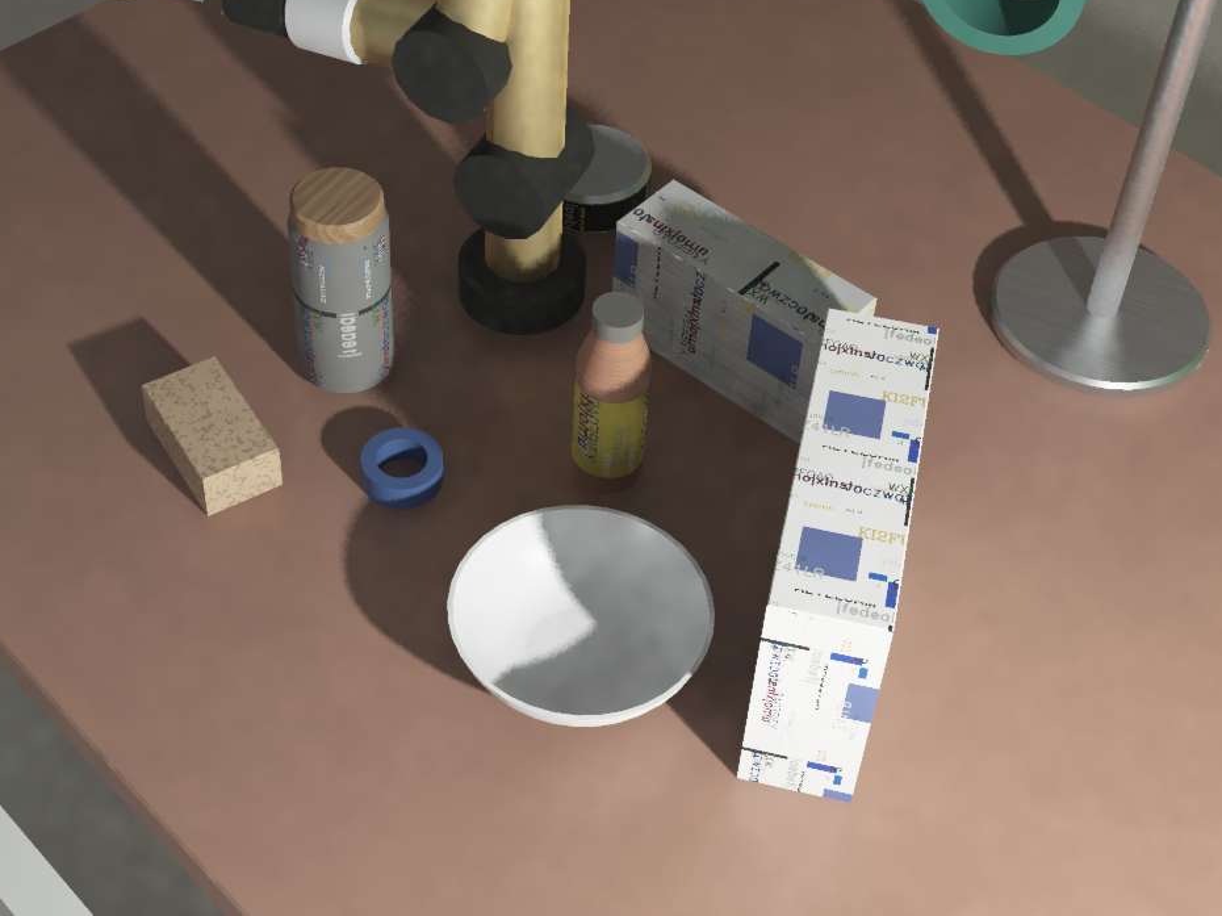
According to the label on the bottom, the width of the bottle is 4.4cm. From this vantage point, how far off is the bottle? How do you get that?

Actual size ≈ 4.4 cm (given)
Edges: (574, 390), (648, 395)
Size in the image = √((648 − 574)² + (395 − 390)²) = 74 px
Focal length ≈ 2040 px
Distance = focal length × actual size / size in the image = 2040 × 4.4 / 74 = 121.3 cm
